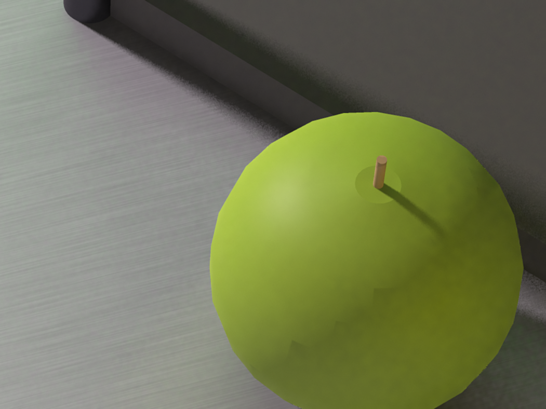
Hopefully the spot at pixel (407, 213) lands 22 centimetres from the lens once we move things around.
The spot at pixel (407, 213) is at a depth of 73 centimetres.
